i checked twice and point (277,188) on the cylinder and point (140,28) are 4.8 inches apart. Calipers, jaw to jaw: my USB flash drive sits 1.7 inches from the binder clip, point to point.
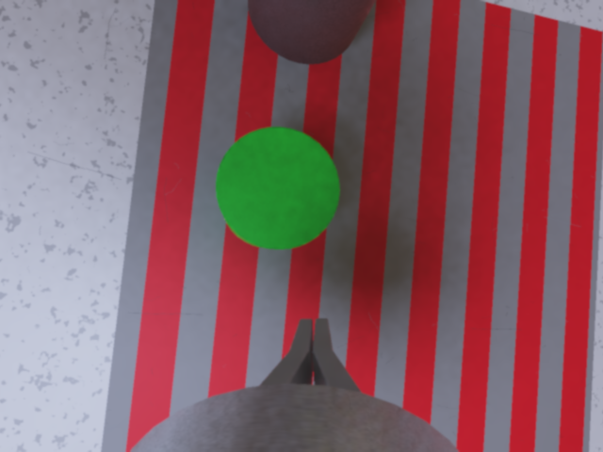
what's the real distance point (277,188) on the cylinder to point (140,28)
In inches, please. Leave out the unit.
4.8

